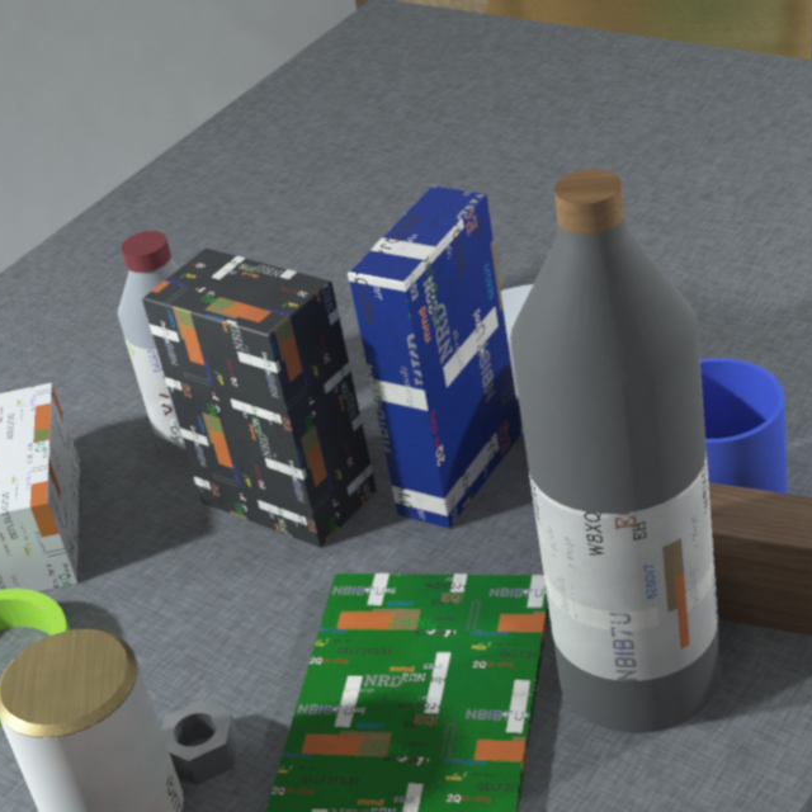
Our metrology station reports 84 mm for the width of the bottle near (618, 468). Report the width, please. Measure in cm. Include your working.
True span = 8.4 cm, as given
No estimate is needed, so the answer is 8.4 cm.
